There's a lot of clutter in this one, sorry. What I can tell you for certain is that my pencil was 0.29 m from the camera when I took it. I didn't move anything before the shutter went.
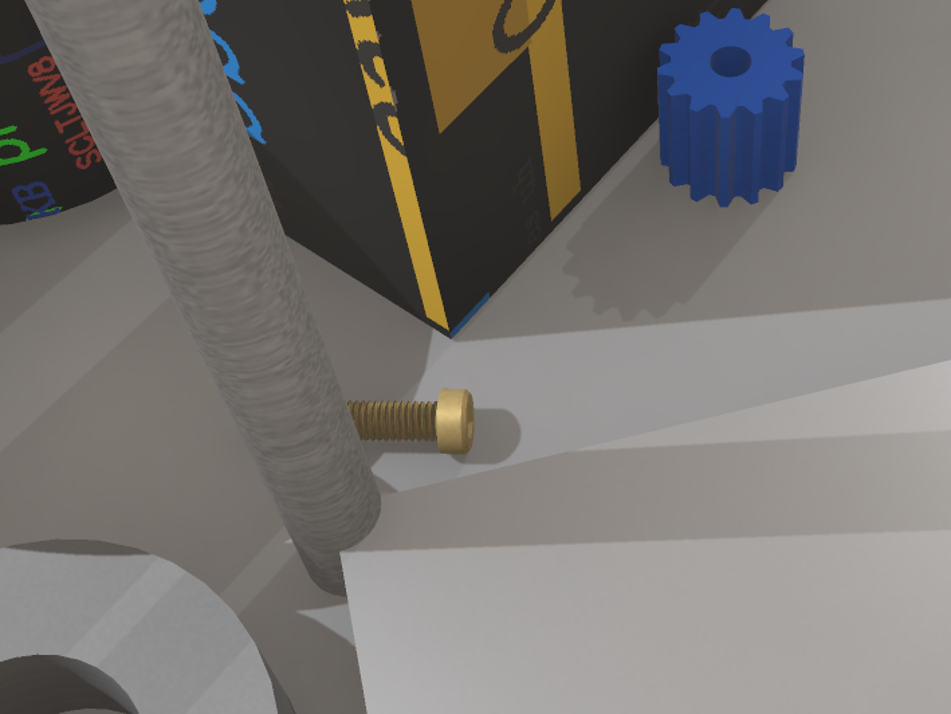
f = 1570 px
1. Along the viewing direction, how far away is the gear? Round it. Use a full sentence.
In camera coordinates, the gear has a depth of 0.23 m.
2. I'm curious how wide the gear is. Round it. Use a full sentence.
Edge to edge, the gear spans 0.02 m.
